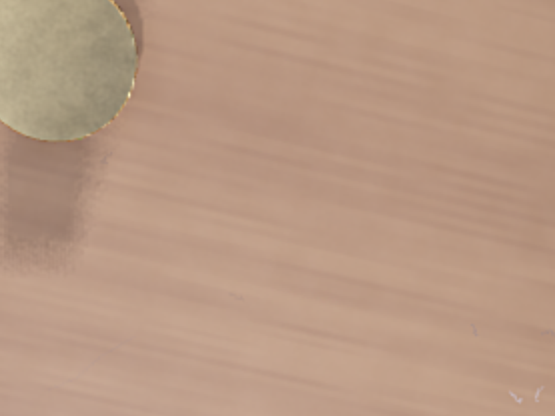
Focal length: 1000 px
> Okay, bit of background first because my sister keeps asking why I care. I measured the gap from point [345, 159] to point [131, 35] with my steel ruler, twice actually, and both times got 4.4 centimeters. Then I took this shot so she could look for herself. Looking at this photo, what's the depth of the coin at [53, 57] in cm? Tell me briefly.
16.9 centimeters.
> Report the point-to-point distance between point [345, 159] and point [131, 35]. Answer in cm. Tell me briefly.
Straight line: 4.4 centimeters.
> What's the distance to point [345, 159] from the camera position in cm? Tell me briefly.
The depth is 18.1 centimeters.
